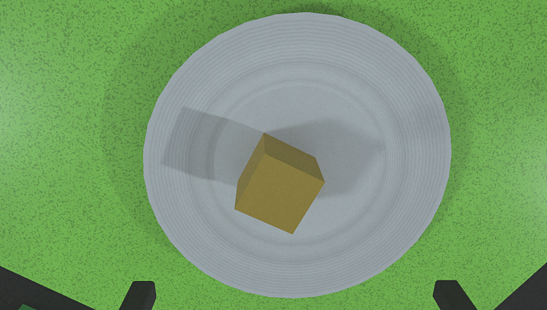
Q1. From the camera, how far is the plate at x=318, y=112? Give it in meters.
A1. 0.222 meters

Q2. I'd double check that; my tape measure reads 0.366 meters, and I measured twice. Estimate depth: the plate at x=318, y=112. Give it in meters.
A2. 0.366 meters

